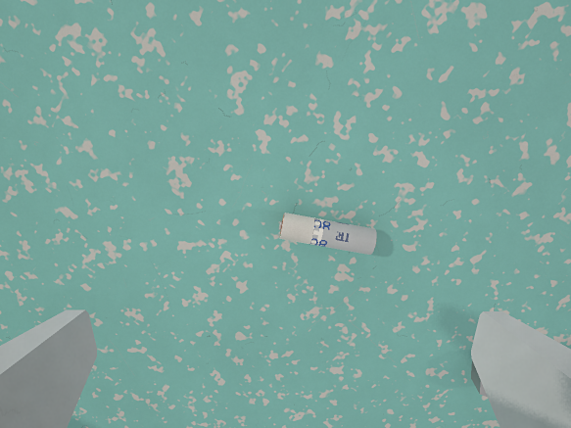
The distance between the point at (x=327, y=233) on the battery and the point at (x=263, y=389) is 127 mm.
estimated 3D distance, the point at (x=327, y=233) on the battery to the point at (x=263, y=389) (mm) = 127
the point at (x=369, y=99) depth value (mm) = 195
